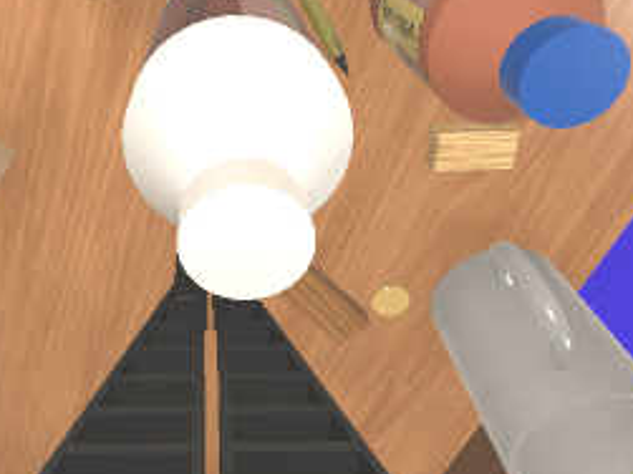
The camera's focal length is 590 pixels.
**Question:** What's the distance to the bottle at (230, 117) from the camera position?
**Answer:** 14.1 cm.

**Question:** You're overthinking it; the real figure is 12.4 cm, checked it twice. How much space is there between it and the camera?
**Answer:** 12.4 cm.

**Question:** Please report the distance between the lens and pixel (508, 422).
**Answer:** 26 cm.

